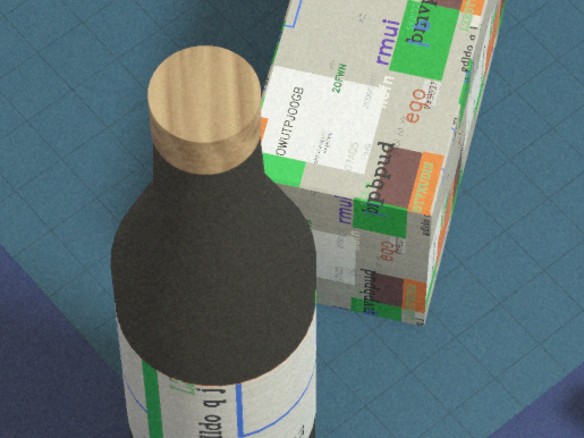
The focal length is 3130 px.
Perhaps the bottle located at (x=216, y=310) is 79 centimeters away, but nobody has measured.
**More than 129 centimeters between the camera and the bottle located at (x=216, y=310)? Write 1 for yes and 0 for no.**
0

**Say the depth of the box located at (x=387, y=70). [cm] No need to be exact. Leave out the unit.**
101

